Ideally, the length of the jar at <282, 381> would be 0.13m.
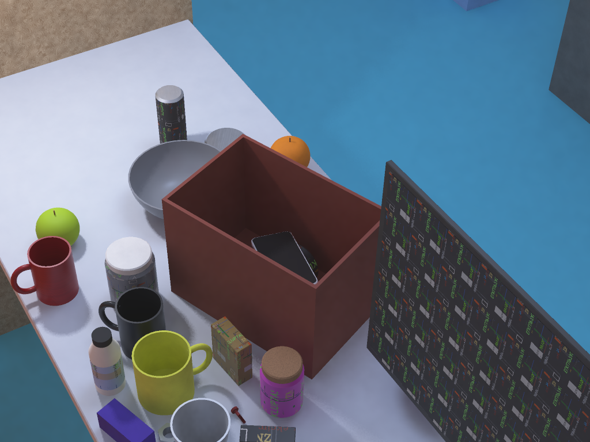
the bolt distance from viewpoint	1.61m
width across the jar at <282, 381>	0.07m
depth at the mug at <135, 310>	1.7m
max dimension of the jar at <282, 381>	0.11m
